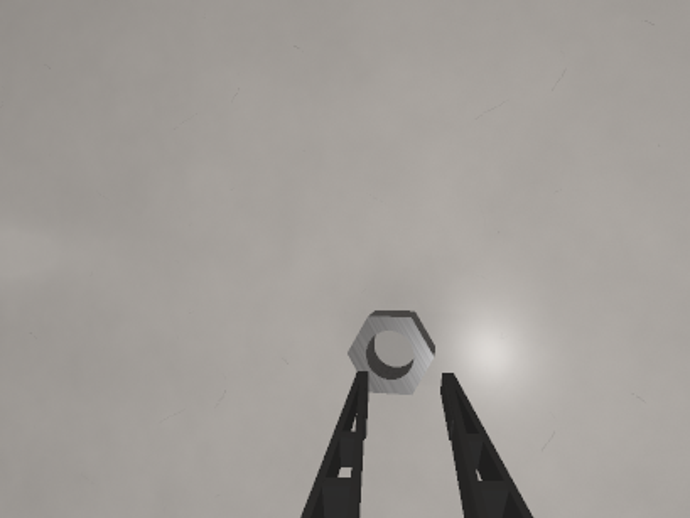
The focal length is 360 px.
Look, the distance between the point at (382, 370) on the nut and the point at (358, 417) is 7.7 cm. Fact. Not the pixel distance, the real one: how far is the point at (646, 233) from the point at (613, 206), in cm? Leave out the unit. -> 2
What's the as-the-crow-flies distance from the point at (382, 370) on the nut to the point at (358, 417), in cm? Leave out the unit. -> 7.7
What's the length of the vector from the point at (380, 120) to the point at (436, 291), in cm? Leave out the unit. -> 10.1
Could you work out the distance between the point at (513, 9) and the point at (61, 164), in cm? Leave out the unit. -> 30.4
